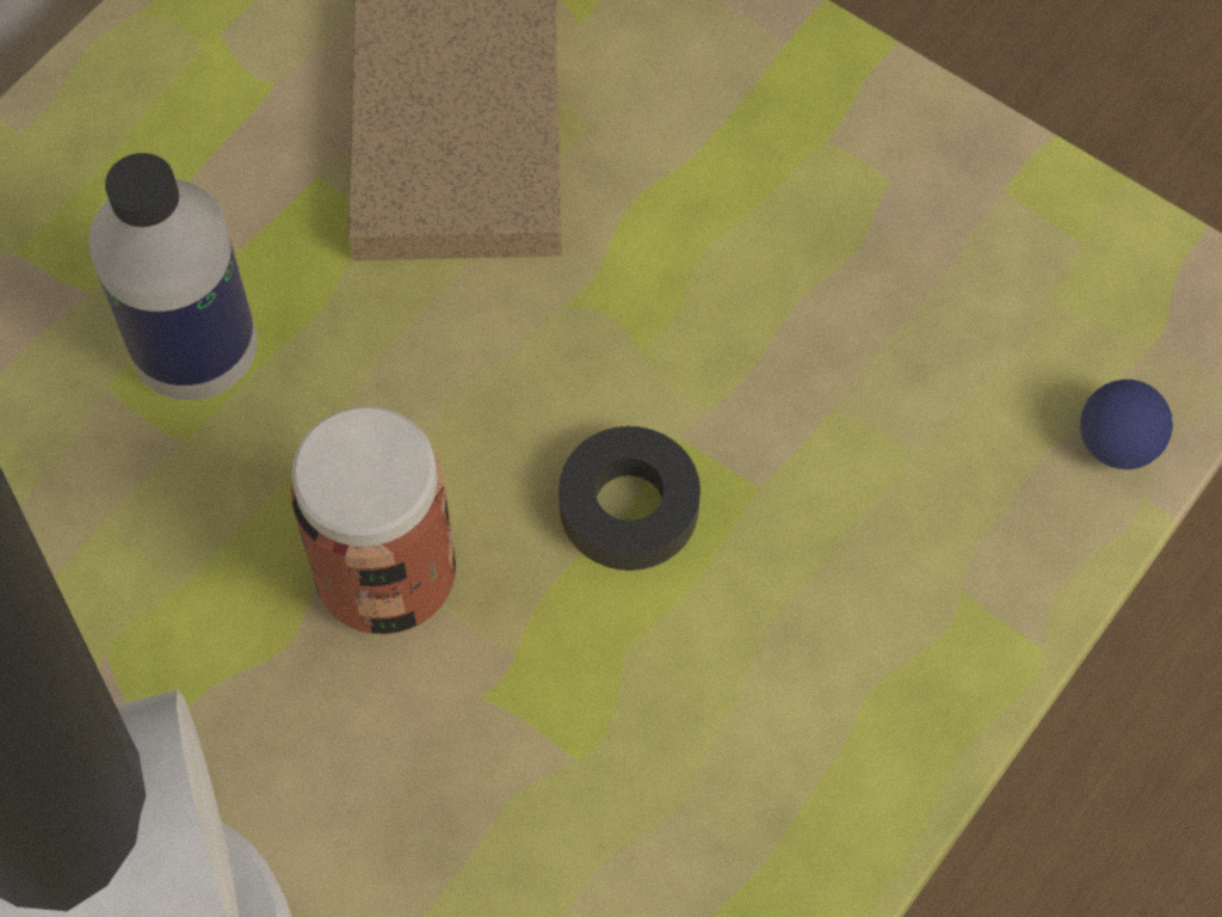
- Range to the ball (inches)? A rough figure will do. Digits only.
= 41
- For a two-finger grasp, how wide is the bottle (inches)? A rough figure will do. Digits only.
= 2
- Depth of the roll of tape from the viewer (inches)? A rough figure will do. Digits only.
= 42
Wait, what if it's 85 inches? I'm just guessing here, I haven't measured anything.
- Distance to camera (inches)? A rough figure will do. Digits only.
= 42
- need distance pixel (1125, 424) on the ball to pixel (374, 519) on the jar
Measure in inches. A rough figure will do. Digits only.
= 14
